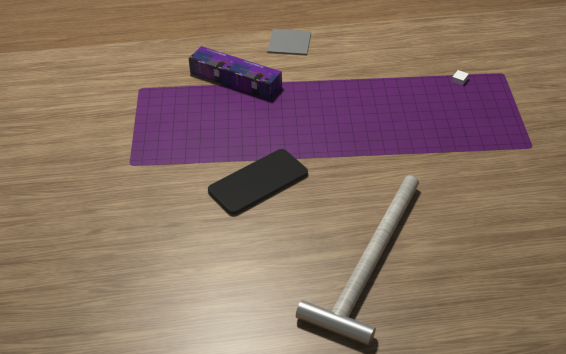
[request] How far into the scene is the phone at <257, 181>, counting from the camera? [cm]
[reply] The camera is 138.3 cm from the phone at <257, 181>.
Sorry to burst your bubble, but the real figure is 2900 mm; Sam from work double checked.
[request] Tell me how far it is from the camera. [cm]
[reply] 290 cm from the camera.
